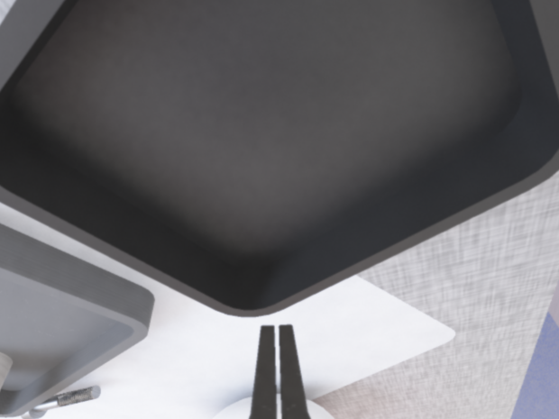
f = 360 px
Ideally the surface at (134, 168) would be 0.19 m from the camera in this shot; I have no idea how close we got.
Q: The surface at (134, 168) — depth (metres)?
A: 0.142
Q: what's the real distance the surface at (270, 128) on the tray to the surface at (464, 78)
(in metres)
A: 0.069
